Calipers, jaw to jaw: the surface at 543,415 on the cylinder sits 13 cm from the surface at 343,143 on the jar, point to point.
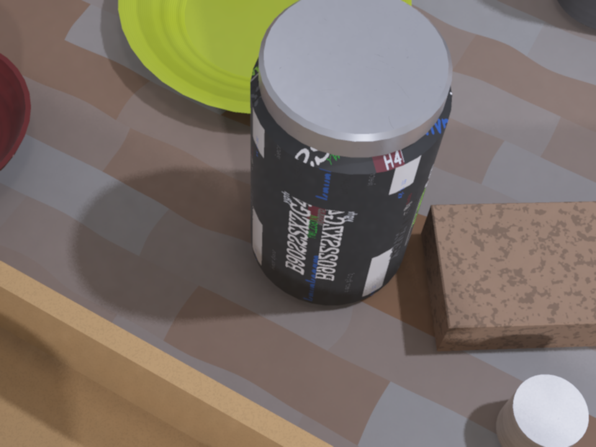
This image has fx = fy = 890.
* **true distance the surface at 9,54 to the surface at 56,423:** 18.2 cm
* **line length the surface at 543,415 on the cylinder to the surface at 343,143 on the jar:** 13 cm
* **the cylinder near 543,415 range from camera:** 31.5 cm
